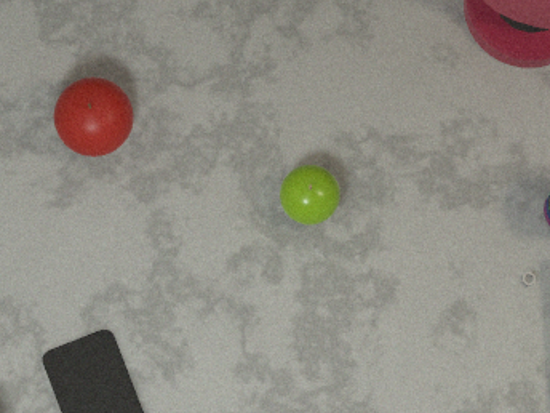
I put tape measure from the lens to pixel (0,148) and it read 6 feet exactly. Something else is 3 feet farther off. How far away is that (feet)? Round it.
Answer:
9 feet
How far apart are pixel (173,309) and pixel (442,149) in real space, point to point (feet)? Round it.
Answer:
1 foot
